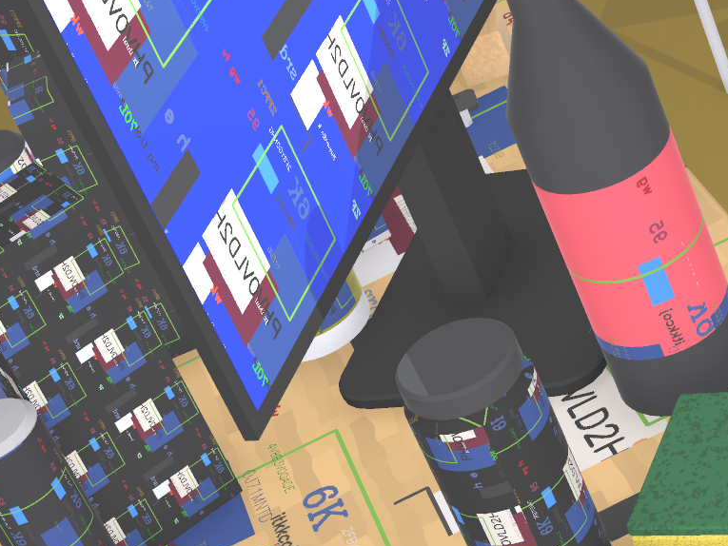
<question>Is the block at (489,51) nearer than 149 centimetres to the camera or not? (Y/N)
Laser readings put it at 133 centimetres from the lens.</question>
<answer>Y.</answer>
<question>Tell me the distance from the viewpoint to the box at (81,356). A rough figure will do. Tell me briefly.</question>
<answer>104 centimetres.</answer>
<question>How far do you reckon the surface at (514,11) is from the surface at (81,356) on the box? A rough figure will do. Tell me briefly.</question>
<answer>It comes to 25 centimetres.</answer>
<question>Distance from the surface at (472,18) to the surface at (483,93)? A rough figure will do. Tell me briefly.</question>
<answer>It comes to 19 centimetres.</answer>
